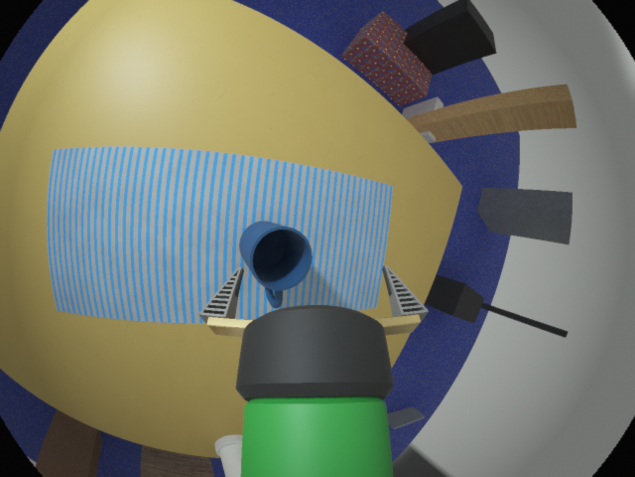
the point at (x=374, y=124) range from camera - 37.2 cm.
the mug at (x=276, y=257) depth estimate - 32.1 cm.
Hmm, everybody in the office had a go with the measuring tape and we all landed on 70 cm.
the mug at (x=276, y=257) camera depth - 70 cm.
